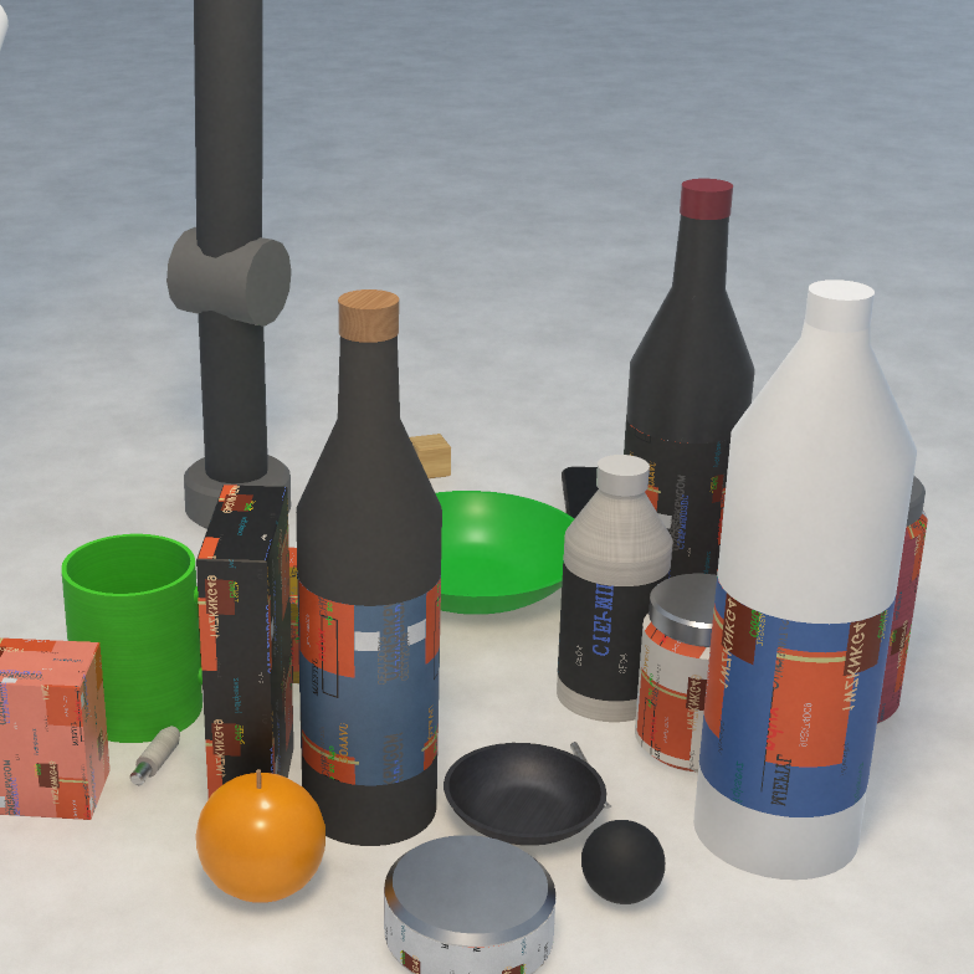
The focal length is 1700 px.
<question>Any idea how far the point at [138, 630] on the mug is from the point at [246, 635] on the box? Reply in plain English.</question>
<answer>The 3D distance between the point at [138, 630] on the mug and the point at [246, 635] on the box comes to 130 mm.</answer>
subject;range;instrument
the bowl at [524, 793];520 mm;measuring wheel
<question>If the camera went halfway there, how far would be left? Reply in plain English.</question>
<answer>That comes to 260 mm.</answer>
